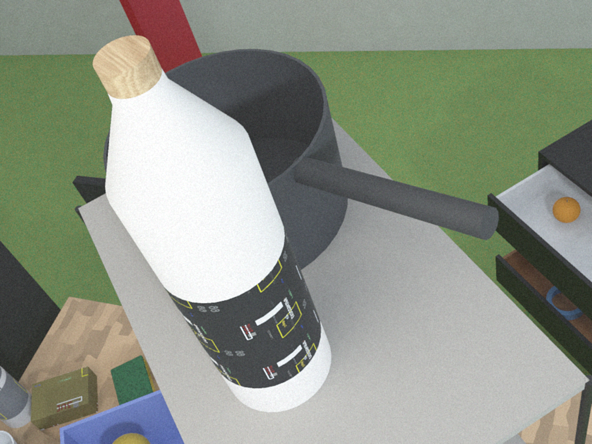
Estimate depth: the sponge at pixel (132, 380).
146 cm
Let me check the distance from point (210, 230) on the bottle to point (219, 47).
326.1 cm
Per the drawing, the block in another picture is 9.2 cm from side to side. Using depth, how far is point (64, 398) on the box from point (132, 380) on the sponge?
14.1 cm
